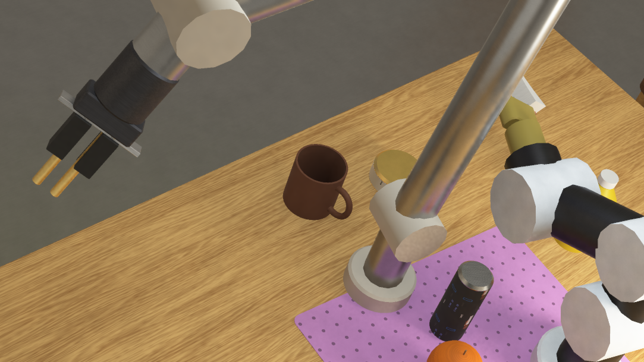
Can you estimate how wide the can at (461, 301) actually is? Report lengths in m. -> 0.05 meters.
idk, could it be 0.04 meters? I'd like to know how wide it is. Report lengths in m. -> 0.05 meters.
